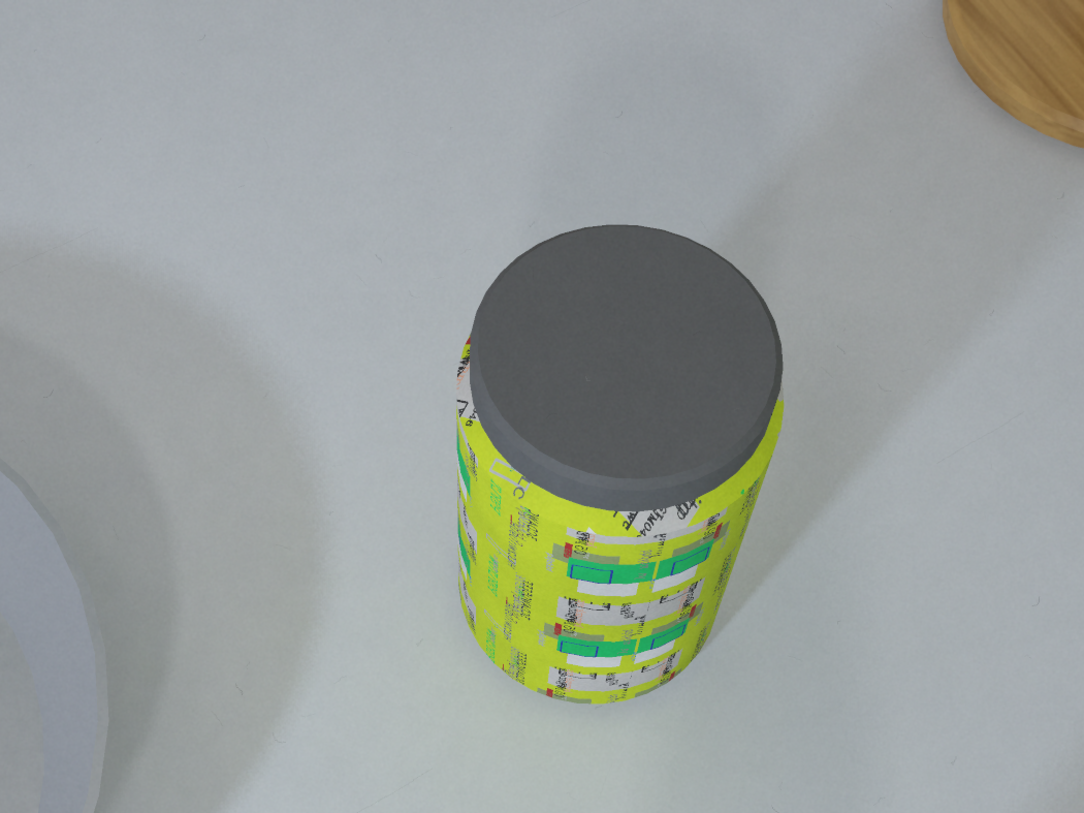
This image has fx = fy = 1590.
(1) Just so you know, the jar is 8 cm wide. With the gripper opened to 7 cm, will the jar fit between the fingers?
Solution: No.
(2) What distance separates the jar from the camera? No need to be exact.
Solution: Depth: 38 cm.
